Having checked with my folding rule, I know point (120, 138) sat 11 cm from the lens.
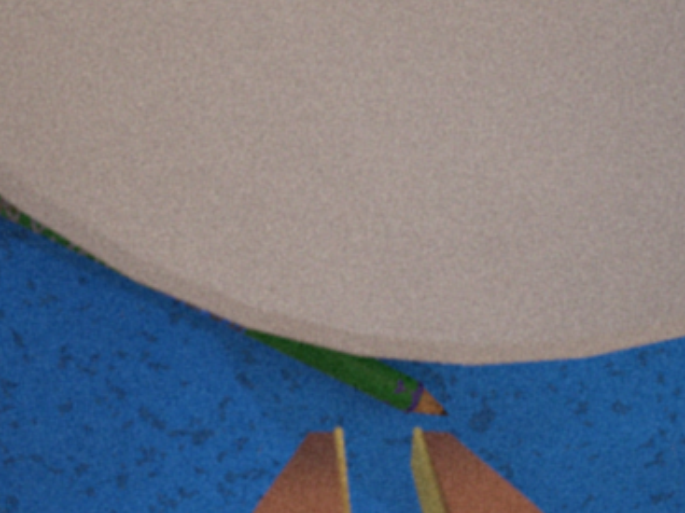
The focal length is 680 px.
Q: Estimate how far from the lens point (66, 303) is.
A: about 16.2 cm
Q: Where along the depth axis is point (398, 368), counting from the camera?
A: about 17.8 cm
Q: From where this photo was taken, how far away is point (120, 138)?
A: 11 cm
